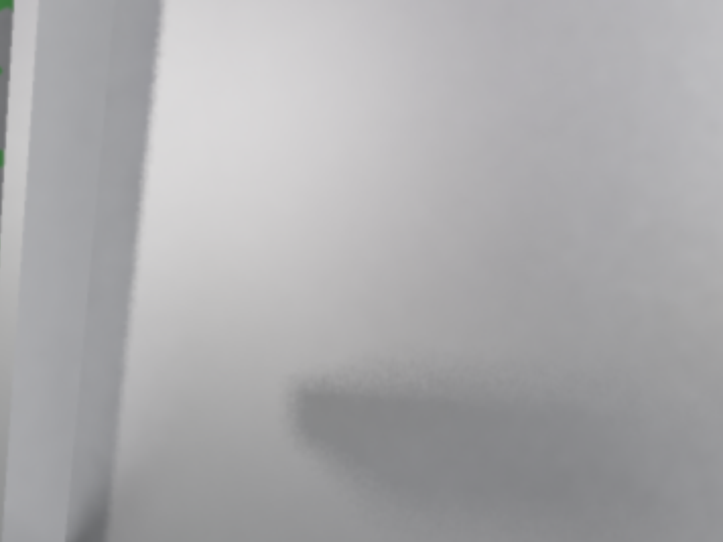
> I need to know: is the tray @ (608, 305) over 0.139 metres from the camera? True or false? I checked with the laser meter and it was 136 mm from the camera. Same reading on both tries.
false
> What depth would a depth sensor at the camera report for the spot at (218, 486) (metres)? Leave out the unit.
0.158
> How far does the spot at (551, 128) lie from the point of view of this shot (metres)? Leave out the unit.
0.132
